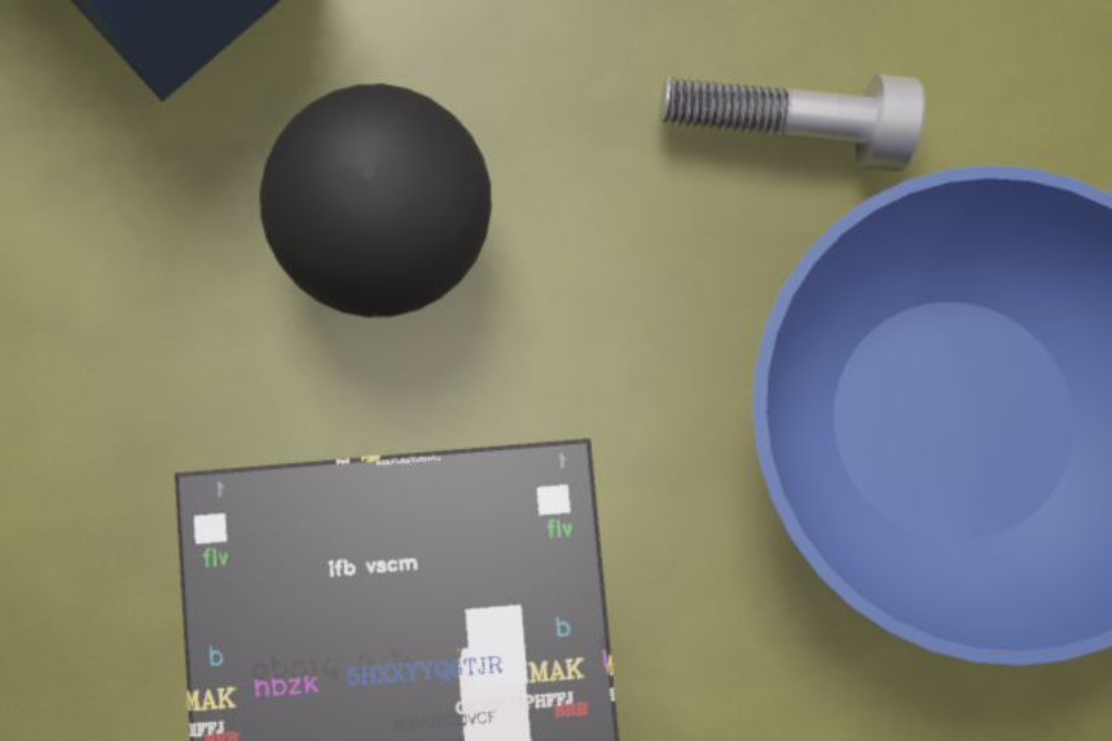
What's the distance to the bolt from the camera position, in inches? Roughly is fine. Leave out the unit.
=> 13
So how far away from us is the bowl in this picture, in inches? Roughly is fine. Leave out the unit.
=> 13
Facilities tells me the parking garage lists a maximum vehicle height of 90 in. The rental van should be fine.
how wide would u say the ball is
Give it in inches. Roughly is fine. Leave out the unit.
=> 2
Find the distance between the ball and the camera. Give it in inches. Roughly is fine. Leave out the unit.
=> 11
